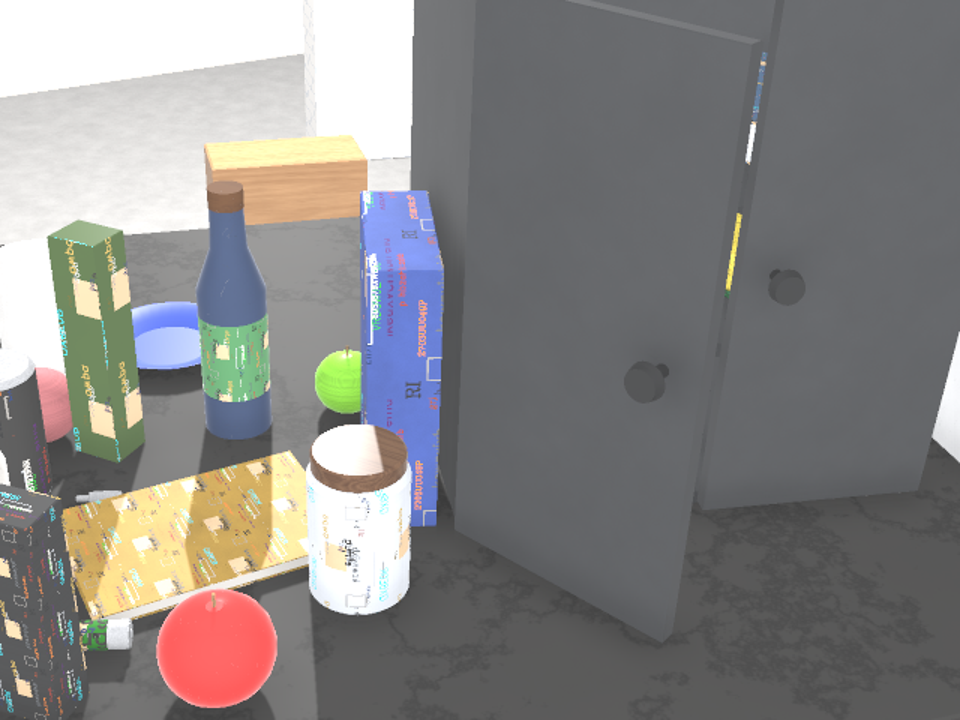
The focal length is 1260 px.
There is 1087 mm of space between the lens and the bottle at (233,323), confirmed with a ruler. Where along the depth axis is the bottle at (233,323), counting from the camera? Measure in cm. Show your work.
Depth = 108.7 cm (as stated)
No estimate is needed, so the answer is 108.7 cm.
